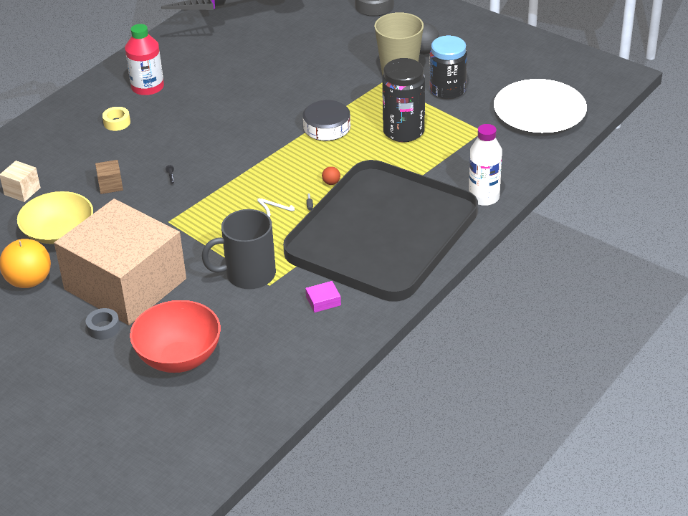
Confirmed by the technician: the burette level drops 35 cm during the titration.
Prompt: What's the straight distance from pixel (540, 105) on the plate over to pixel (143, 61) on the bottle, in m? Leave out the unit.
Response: 0.73

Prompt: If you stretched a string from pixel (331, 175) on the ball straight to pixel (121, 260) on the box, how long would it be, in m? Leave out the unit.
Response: 0.43

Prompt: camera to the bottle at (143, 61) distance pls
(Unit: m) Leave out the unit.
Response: 2.61

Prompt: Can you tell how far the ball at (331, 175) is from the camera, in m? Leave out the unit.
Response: 2.41

